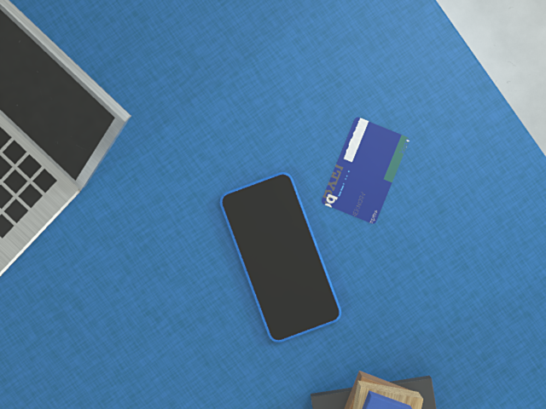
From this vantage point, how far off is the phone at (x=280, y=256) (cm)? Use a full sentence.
In camera coordinates, the phone at (x=280, y=256) has a depth of 172 cm.
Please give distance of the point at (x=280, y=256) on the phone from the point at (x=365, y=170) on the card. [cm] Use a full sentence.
The 3D distance between the point at (x=280, y=256) on the phone and the point at (x=365, y=170) on the card comes to 11 cm.
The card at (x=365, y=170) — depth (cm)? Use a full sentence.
The camera sees the card at (x=365, y=170) at a depth of 172 cm.
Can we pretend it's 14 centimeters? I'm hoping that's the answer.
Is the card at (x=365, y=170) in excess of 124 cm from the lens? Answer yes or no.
yes
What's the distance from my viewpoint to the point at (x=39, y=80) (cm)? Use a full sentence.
The depth of the point at (x=39, y=80) is 160 cm.
